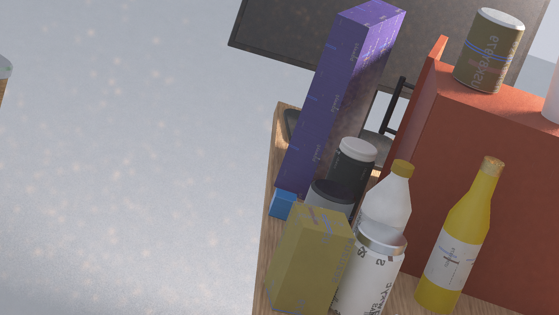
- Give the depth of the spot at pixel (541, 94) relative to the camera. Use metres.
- 5.81 meters
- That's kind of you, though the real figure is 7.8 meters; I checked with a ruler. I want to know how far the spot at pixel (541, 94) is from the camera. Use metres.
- 7.8 meters
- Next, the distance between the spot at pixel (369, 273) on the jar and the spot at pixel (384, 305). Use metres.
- 0.09 meters
